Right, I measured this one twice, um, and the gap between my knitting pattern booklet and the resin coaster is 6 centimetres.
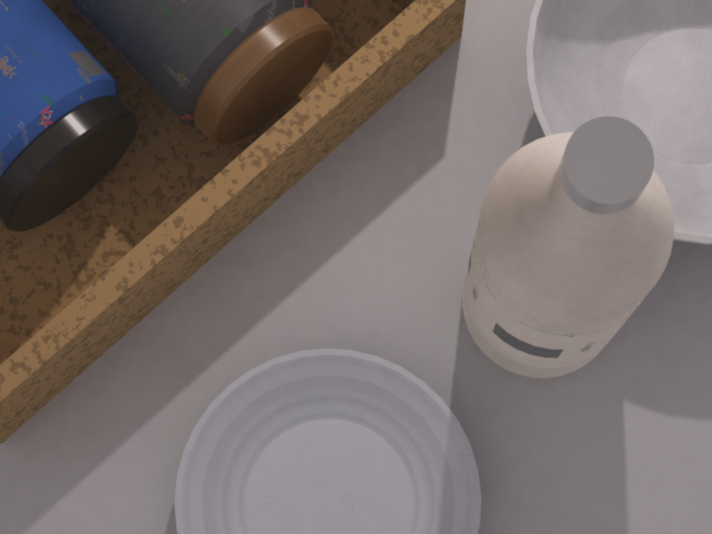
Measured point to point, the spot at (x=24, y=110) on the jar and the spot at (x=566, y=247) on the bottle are 28.2 centimetres apart.
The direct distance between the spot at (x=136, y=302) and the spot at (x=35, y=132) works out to 9.3 centimetres.
